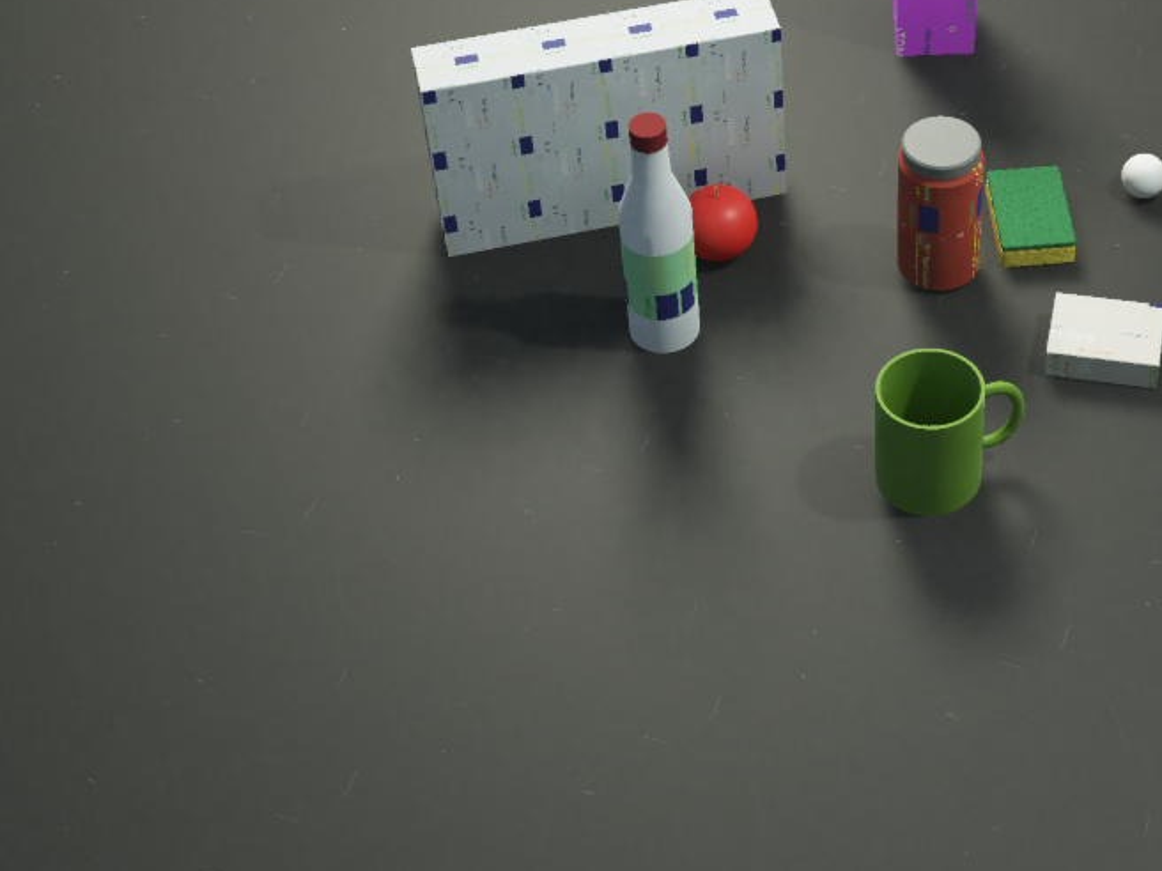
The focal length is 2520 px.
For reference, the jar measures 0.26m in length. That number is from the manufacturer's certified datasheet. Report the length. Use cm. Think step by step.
Actual span = 26.0 cm (given)
There's nothing to calculate: the length is 26.0 cm.
